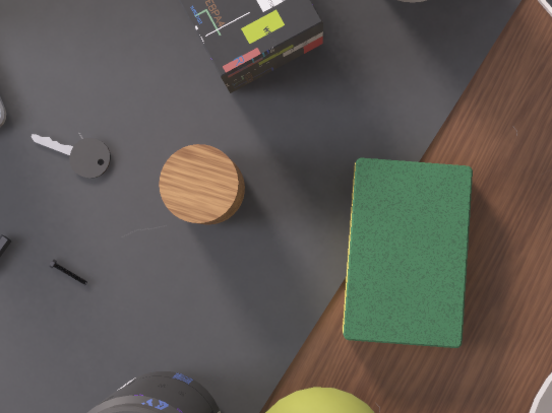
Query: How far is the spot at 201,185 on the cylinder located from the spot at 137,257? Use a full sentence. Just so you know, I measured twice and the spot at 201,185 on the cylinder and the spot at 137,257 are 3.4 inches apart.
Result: Measured point to point, the spot at 201,185 on the cylinder and the spot at 137,257 are 3.4 inches apart.
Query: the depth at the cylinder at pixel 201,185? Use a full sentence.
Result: The cylinder at pixel 201,185 has a depth from the camera of 26.5 inches.
